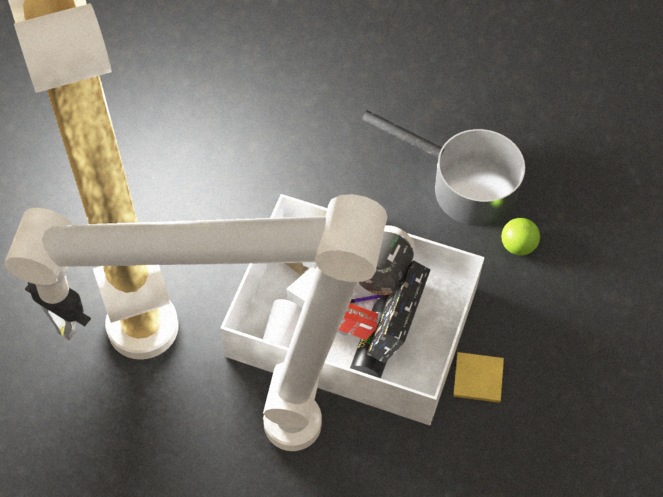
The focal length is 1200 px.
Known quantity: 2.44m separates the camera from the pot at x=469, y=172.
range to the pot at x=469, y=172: 2.44m
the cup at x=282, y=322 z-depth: 2.2m
